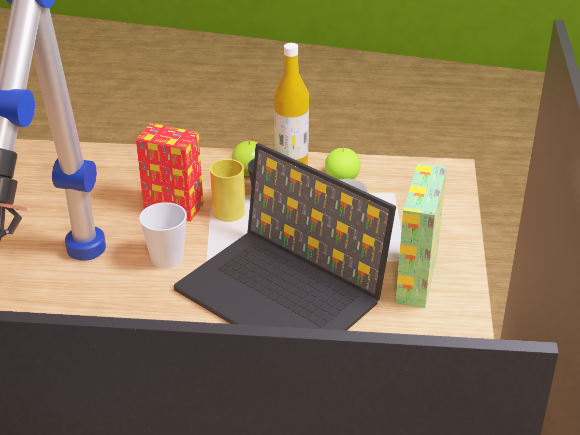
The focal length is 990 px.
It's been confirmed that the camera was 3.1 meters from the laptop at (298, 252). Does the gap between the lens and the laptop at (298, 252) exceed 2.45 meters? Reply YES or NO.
YES

